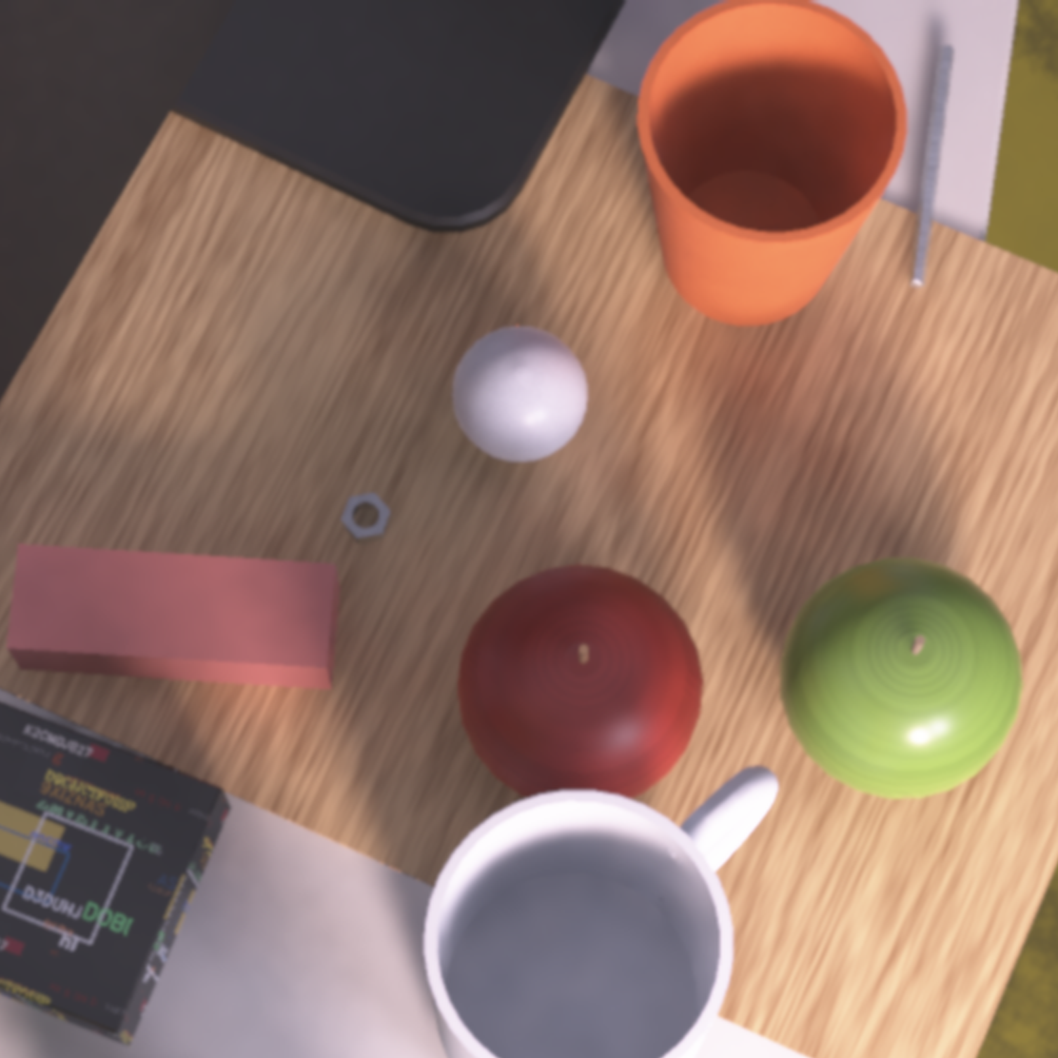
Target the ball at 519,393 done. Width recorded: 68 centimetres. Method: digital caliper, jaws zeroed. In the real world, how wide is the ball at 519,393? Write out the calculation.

68 centimetres can't be right, so I'll go by the picture.
Distance from the camera ≈ 85.7 cm
Edges: (454, 394), (584, 394)
Span in pixels = 584 - 454 = 130 px
Focal length ≈ 2940 px
Physical span = distance from the camera * span in pixels / focal length = 85.7 * 130 / 2940 = 3.8 cm
